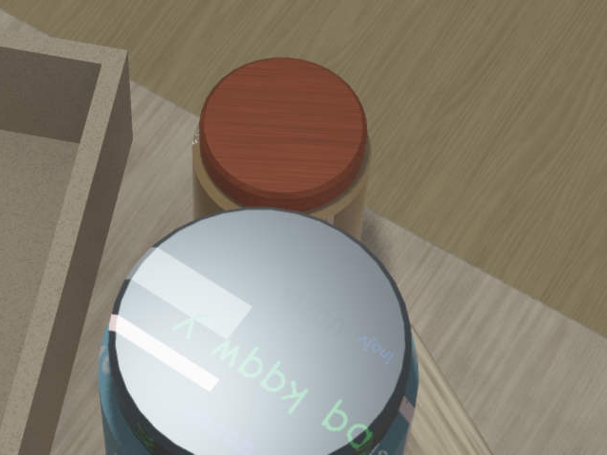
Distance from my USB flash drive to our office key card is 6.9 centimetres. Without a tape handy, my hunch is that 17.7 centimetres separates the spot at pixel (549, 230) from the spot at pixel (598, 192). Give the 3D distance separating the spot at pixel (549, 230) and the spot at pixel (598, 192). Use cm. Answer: Looks like 5.8 centimetres.
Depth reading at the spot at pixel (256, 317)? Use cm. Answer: The camera is 52.3 centimetres from the spot at pixel (256, 317).
